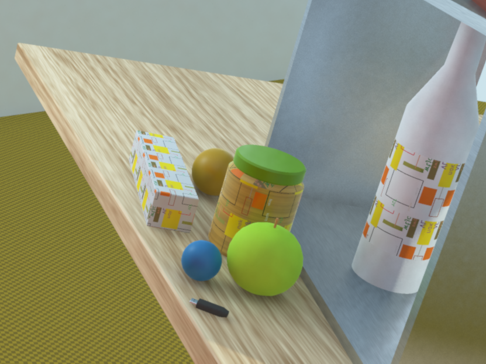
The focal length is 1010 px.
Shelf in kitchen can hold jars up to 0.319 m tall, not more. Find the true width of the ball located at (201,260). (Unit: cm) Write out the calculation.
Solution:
Depth: about 97.9 cm
Edges: (187, 274), (215, 246)
Span in the image = sqrt((215 - 187)^2 + (274 - 246)^2) = 40 px
Physical span = depth * span in the image / focal length = 97.9 * 40 / 1010 = 3.9 cm
